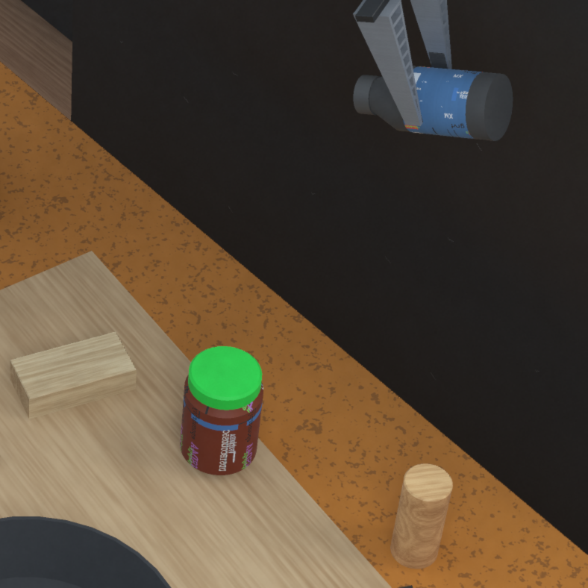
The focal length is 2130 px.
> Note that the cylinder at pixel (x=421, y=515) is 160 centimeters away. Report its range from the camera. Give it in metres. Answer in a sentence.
The z-distance from the camera to the cylinder at pixel (x=421, y=515) is 1.6 meters.
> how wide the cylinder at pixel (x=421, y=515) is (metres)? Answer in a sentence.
Width-wise, the cylinder at pixel (x=421, y=515) comes in at 0.04 meters.
